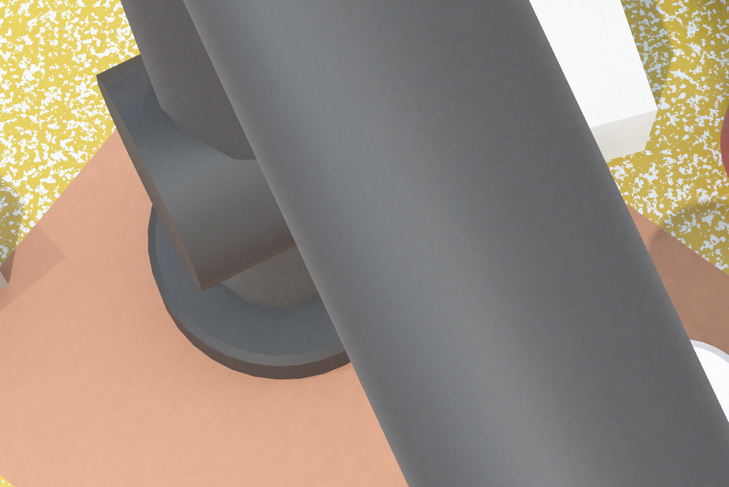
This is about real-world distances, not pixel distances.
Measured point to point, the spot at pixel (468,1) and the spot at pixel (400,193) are 5 cm apart.
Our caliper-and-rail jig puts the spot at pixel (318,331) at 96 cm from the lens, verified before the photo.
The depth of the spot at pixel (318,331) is 96 cm.
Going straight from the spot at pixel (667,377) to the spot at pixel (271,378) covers 53 cm.
